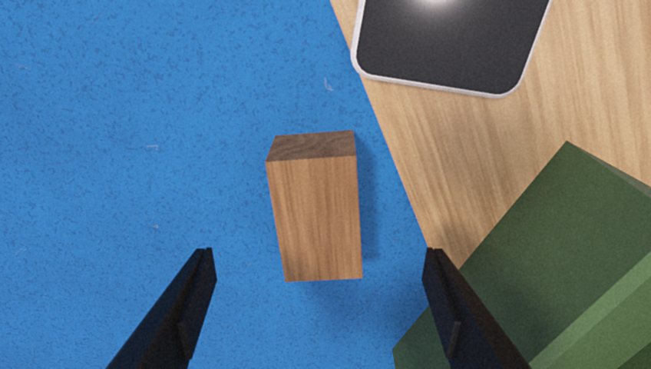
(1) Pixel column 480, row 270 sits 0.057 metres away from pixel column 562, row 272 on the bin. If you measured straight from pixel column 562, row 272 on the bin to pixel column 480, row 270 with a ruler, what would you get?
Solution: 0.057 metres
